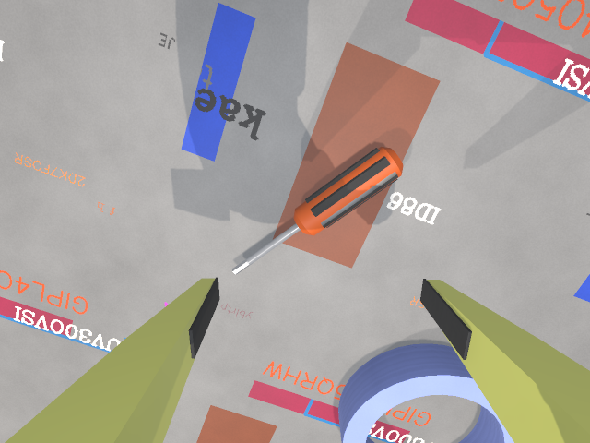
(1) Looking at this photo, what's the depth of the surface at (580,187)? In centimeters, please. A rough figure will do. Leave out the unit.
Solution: 15
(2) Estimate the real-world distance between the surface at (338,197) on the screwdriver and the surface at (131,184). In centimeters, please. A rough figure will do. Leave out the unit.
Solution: 11
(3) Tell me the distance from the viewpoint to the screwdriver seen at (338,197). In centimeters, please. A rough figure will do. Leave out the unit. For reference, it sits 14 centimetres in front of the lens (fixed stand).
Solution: 14
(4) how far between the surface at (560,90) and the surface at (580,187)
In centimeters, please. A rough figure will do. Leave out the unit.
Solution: 5
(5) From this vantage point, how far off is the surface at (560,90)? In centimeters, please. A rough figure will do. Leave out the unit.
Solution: 14
